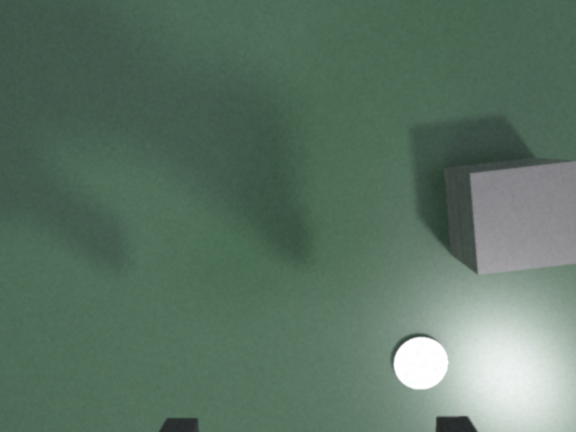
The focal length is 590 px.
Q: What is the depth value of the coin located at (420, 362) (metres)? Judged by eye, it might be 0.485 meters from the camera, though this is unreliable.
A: About 0.209 meters from the camera.
